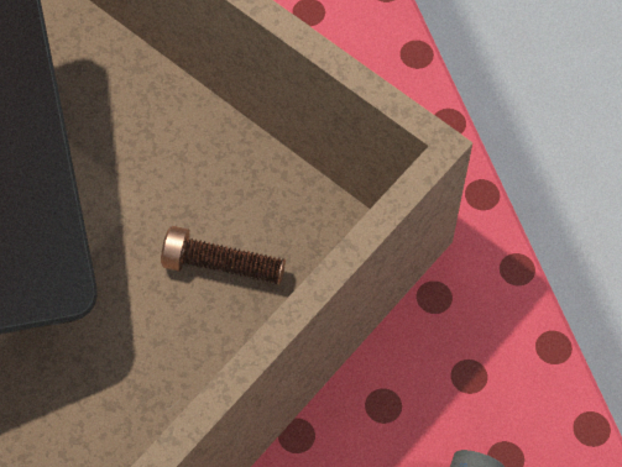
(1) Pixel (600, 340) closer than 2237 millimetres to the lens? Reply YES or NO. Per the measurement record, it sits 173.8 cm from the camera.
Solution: YES
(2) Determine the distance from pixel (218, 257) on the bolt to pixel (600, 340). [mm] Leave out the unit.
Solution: 1019
